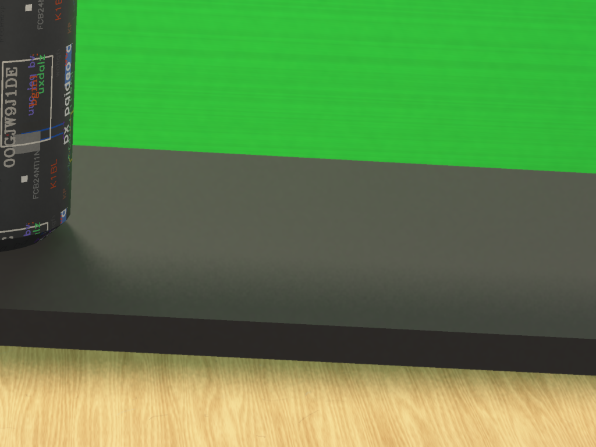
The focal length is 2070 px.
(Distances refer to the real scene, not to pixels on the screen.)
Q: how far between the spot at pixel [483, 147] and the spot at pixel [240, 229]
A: 70.2 centimeters
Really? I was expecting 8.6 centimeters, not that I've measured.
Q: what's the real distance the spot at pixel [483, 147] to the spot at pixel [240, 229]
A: 70.2 centimeters
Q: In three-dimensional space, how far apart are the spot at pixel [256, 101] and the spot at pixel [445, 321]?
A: 74.7 centimeters
